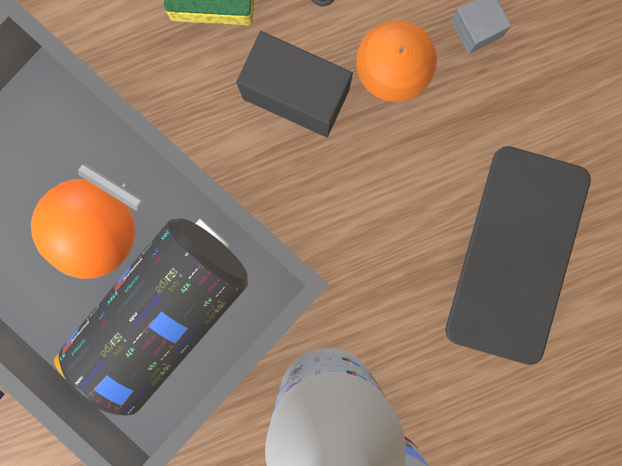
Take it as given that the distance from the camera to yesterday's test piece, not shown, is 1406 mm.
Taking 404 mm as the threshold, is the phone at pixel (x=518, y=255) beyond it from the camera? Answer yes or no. yes
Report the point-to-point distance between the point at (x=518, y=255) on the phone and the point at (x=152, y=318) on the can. 285 mm
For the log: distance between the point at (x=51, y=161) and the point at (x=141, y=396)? 213 mm
